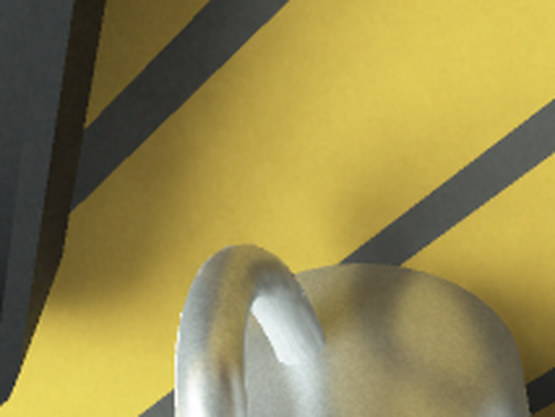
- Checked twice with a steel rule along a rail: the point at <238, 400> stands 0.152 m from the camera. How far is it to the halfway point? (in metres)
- 0.076 m.
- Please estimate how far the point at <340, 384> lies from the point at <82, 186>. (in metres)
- 0.071 m.
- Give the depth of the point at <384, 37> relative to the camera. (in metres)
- 0.189 m.
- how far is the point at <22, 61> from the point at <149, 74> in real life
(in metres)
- 0.024 m.
